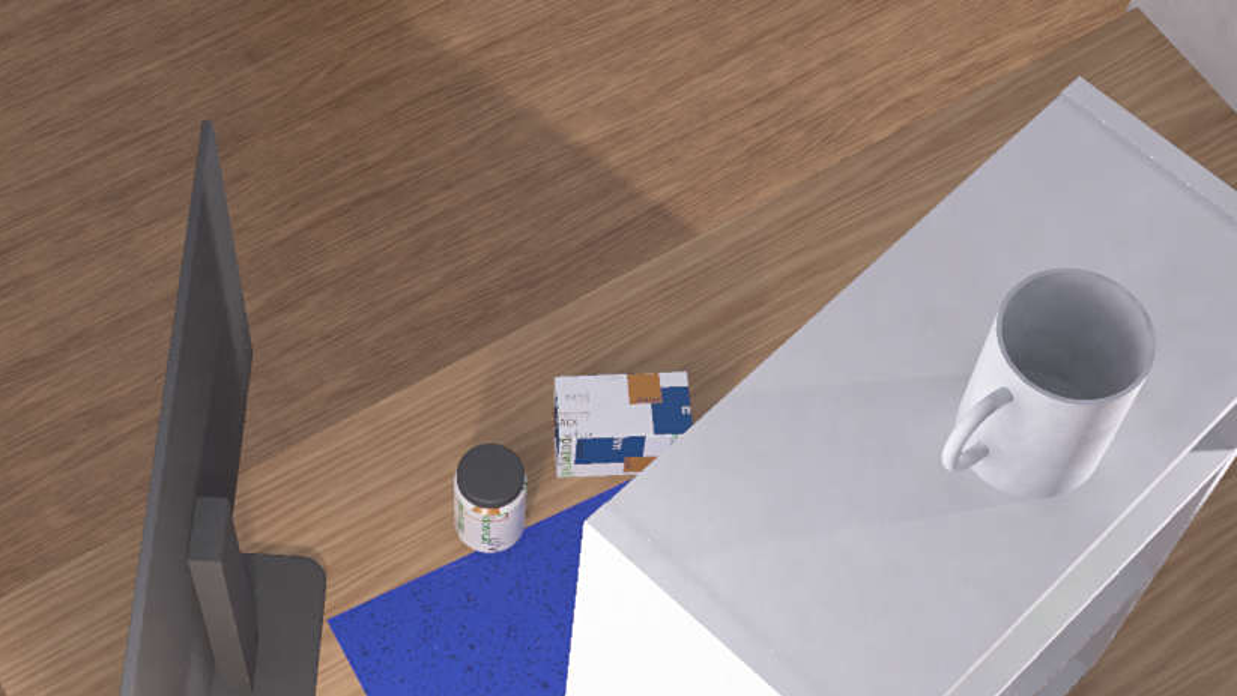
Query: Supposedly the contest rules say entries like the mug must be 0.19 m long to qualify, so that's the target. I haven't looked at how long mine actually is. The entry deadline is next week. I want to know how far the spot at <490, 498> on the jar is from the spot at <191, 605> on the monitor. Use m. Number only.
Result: 0.31
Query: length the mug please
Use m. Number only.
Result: 0.14
